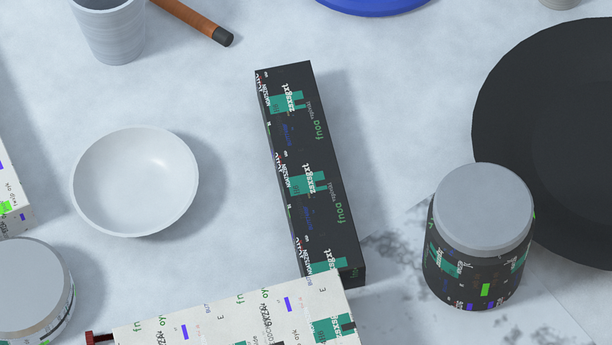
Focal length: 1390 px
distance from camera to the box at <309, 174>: 1.09 m
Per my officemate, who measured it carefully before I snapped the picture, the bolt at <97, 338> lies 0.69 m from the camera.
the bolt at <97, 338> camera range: 0.69 m
